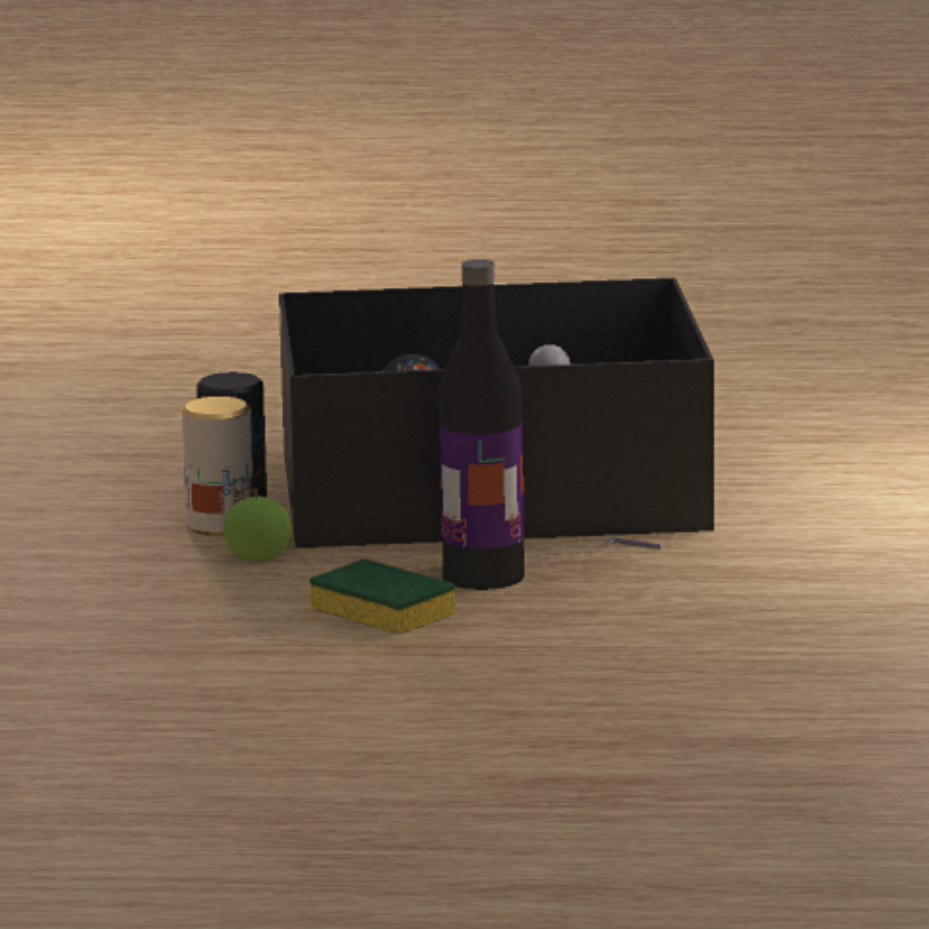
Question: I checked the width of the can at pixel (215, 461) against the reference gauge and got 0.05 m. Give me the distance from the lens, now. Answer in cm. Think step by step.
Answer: Actual size ≈ 5.0 cm (your figure)
Endpoints: (185, 467), (251, 465)
Size in pixels = √((251 − 185)² + (467 − 465)²) = 66 px
Focal length ≈ 4440 px
Distance = focal length × actual size ÷ size in pixels = 4440 × 5.0 ÷ 66 = 336.4 cm
